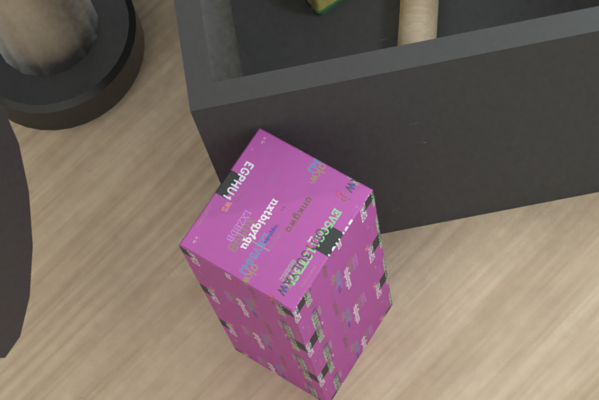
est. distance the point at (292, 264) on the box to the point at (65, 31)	0.28 meters
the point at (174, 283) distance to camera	0.93 meters
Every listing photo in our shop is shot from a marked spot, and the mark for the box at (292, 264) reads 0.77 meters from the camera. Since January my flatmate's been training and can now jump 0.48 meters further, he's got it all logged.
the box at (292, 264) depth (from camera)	0.77 meters
